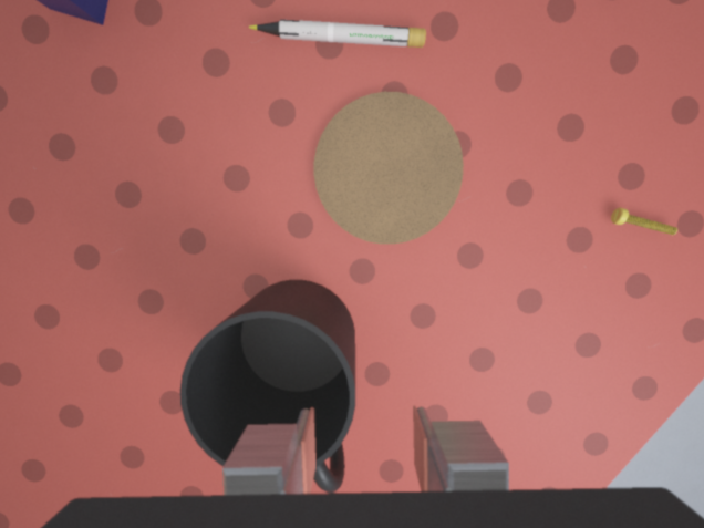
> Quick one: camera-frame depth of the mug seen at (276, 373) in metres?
0.289
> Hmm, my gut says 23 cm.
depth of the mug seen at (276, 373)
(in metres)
0.289
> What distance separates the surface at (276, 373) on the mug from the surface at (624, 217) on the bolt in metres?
0.267
